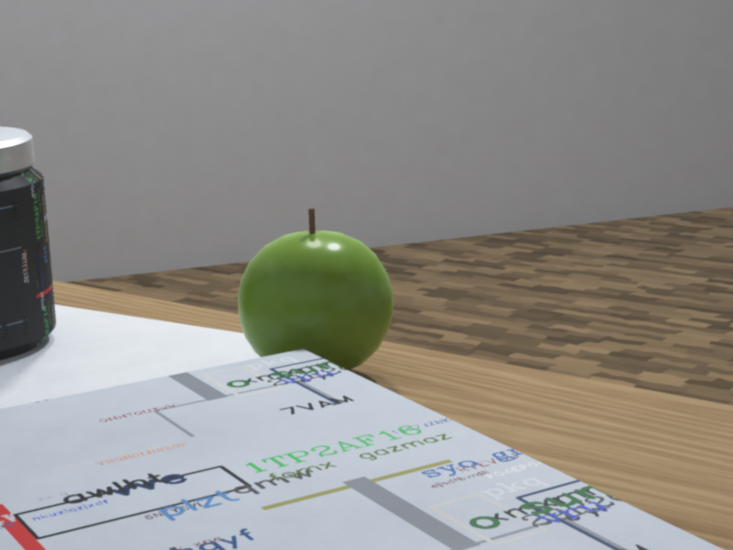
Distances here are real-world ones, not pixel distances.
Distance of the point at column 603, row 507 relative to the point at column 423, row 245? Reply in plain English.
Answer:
Going straight from the point at column 423, row 245 to the point at column 603, row 507 covers 3279 millimeters.
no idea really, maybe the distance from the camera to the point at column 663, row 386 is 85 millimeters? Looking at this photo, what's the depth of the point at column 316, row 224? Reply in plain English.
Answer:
The z-distance from the camera to the point at column 316, row 224 is 3602 millimeters.
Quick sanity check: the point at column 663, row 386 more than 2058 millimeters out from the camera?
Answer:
yes
